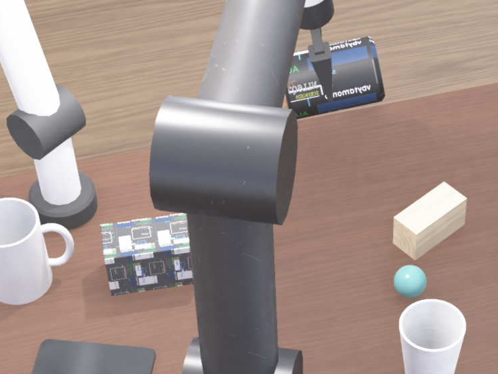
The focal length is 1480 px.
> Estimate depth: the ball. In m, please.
1.93
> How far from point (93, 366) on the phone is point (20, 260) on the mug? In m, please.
0.17
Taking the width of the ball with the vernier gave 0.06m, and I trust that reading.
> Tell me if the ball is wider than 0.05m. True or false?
True
